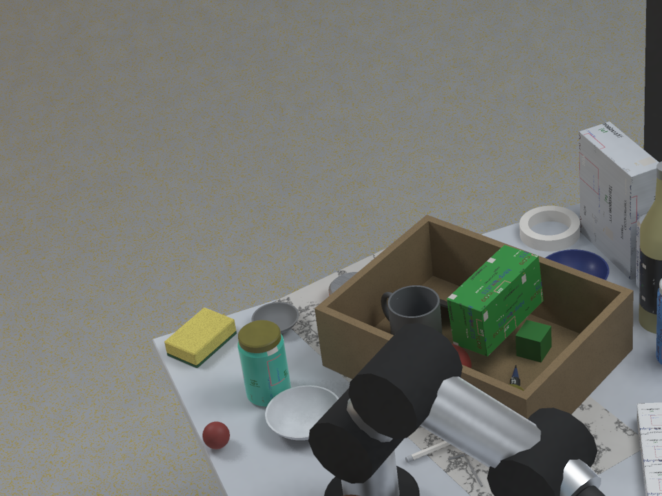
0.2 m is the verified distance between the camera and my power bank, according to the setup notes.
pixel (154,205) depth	4.1 m
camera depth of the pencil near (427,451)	2.3 m
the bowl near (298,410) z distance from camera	2.4 m
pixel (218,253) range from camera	3.9 m
